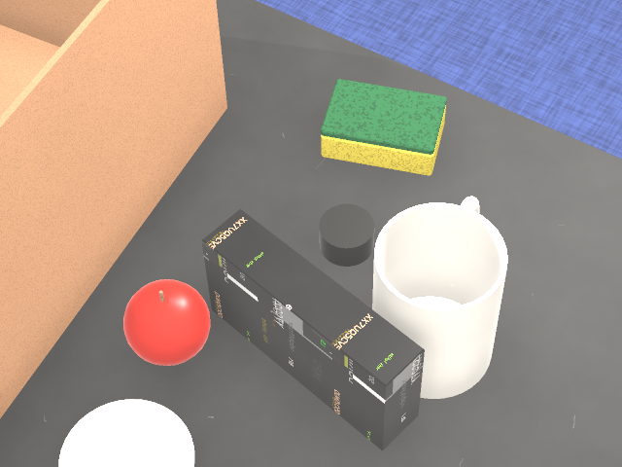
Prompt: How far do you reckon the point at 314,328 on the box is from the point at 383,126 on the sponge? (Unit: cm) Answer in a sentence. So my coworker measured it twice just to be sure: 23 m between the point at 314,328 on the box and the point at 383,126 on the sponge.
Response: That 23 m doesn't fit this picture. I'd estimate 23 cm.

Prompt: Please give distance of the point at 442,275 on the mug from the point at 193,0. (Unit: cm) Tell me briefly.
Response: Looks like 26.5 cm.

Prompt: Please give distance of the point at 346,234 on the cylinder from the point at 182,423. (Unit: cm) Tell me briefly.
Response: About 18.4 cm, straight-line.

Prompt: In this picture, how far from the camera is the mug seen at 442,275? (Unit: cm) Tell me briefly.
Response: Close to 91.7 cm.

